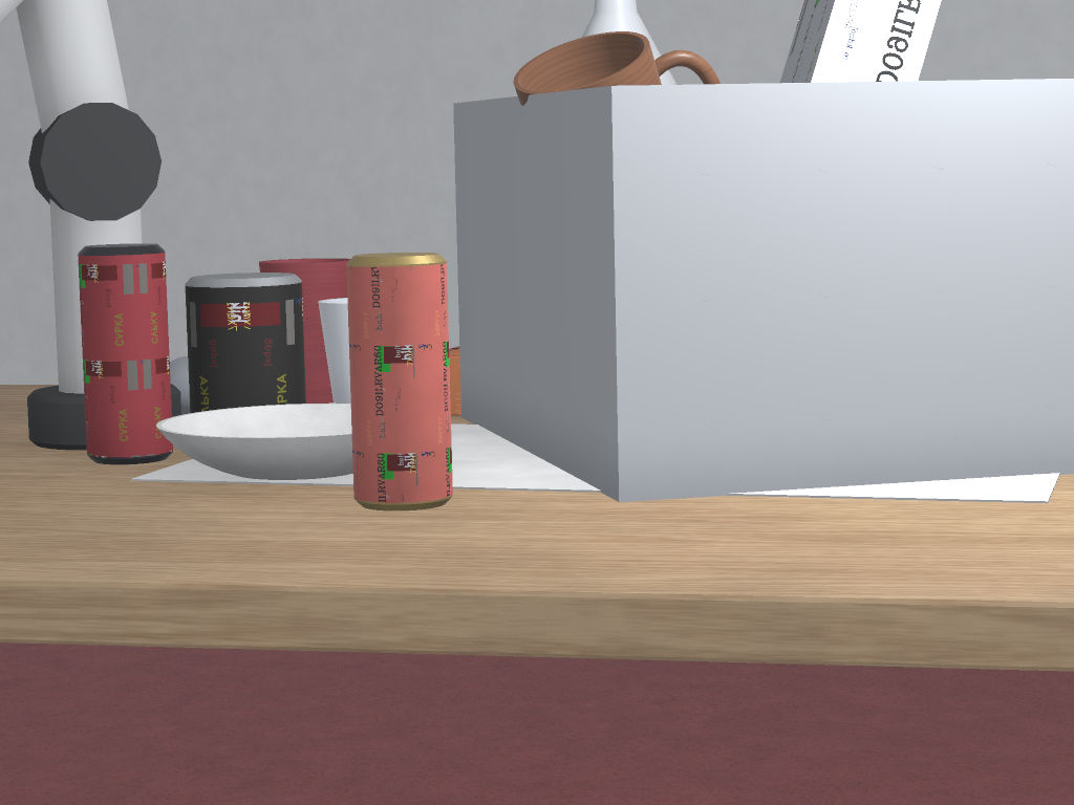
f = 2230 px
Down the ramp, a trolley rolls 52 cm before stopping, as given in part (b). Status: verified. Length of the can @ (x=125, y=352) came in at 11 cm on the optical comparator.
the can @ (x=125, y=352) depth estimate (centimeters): 111
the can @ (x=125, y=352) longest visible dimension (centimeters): 11
